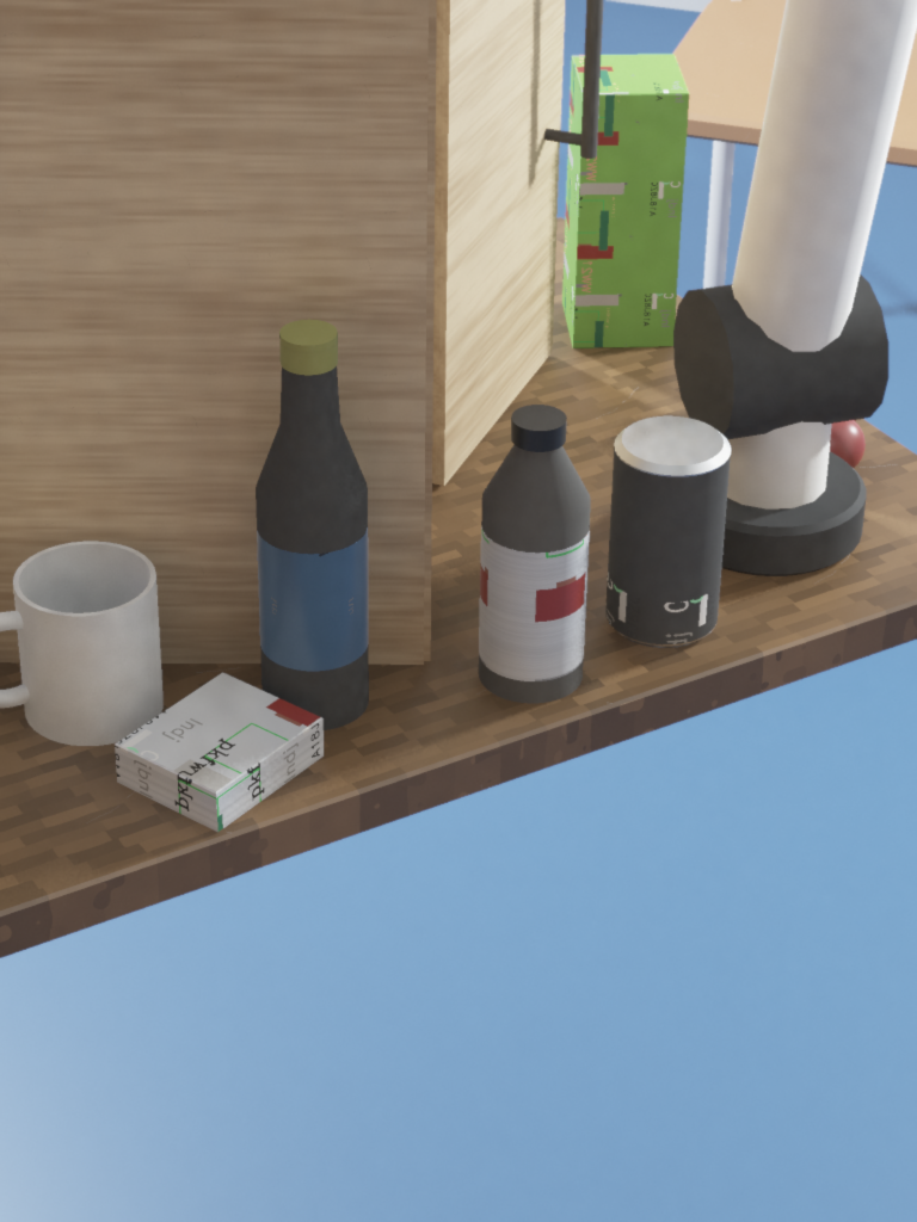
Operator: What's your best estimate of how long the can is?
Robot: Approx. 13 cm
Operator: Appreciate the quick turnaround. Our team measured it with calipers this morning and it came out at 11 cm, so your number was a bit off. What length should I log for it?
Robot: 11 cm
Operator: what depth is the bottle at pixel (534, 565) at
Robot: Approx. 119 cm
